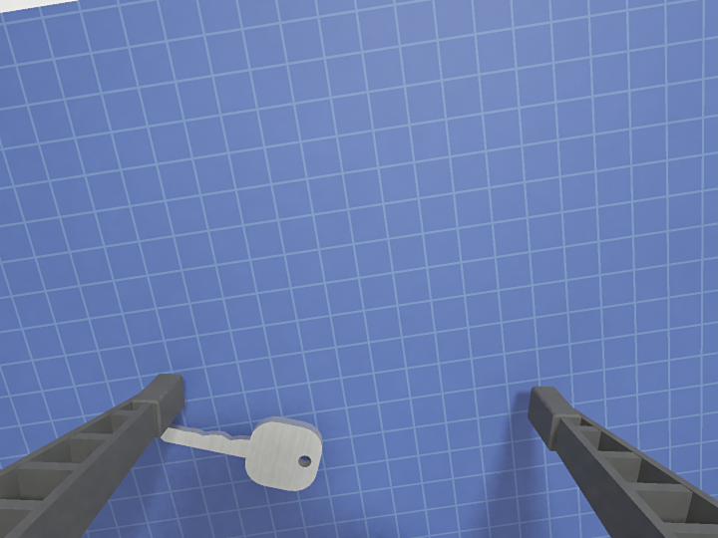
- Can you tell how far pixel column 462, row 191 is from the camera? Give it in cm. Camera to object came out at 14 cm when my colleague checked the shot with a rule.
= 14
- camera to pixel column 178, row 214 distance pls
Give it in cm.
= 14
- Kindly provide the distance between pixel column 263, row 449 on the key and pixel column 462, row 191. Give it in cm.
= 11.6
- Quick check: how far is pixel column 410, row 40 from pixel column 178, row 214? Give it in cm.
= 9.4
